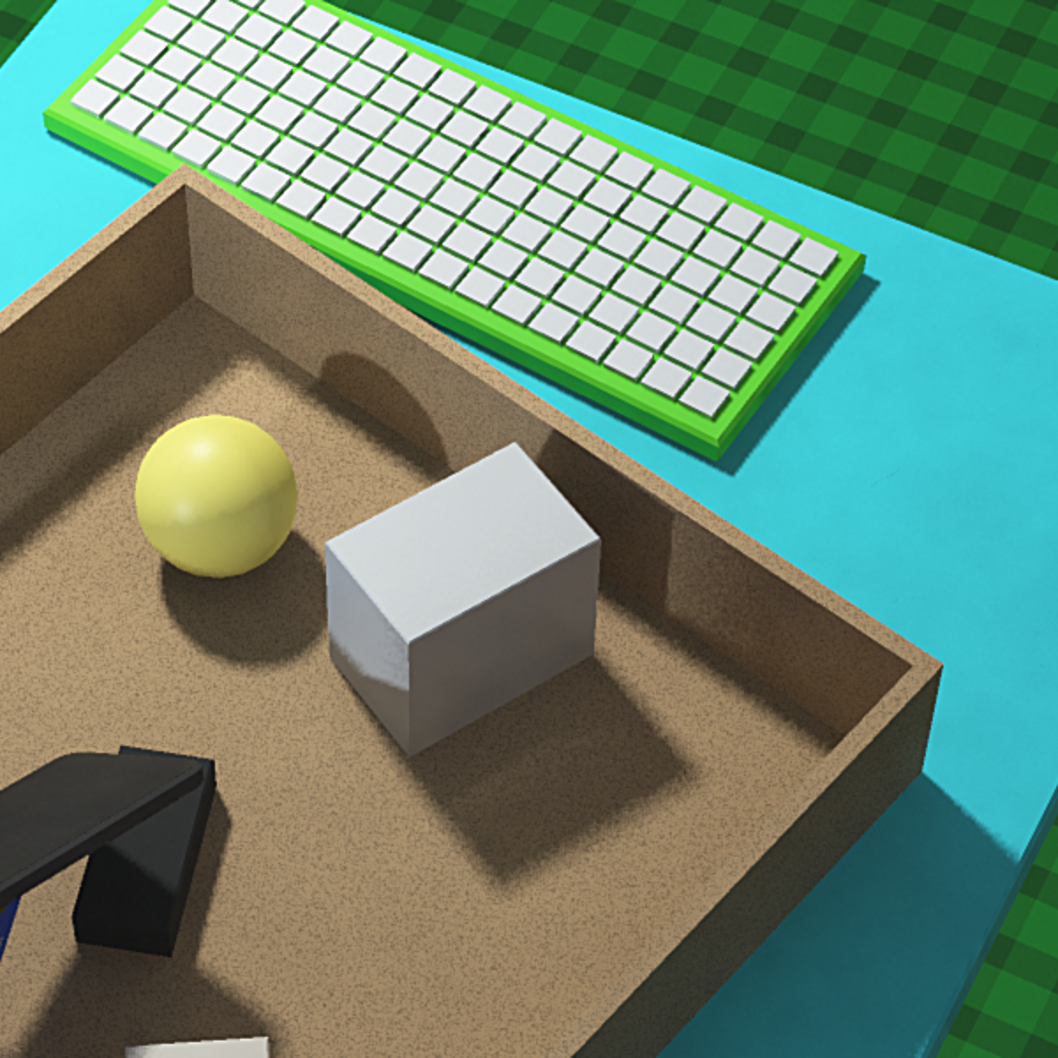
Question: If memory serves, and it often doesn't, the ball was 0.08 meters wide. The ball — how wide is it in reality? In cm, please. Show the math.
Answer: Depth ≈ 144.3 cm
Endpoints: (144, 532), (287, 460)
Size in the image = √((287 - 144)² + (532 - 460)²) = 160 px
Focal length ≈ 3550 px
True size = depth · size in the image / focal length = 144.3 · 160 / 3550 = 6.5 cm
